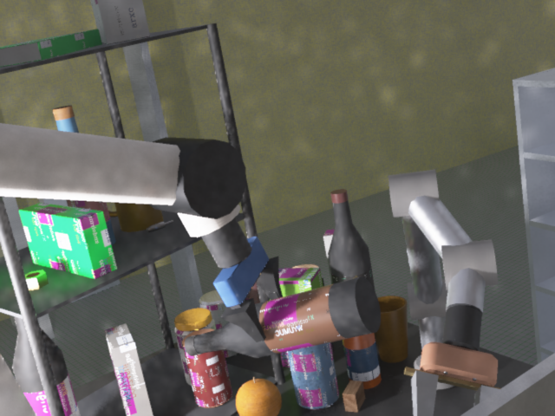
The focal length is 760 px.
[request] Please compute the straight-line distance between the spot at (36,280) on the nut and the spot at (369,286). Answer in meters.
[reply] 0.473 metres.
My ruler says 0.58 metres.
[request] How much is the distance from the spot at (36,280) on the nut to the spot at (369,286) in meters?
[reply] 0.58 metres.
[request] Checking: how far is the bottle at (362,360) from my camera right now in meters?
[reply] 1.56 metres.
